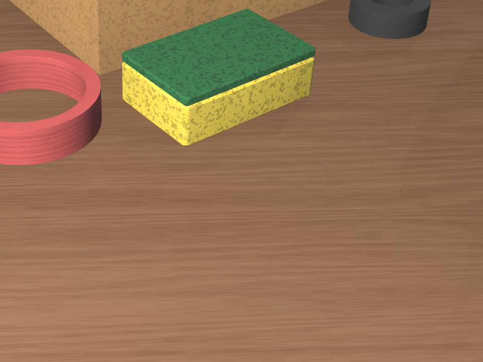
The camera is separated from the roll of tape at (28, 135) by 0.566 metres.
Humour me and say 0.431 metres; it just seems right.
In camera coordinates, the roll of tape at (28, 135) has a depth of 0.566 metres.
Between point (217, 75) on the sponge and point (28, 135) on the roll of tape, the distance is 0.117 metres.
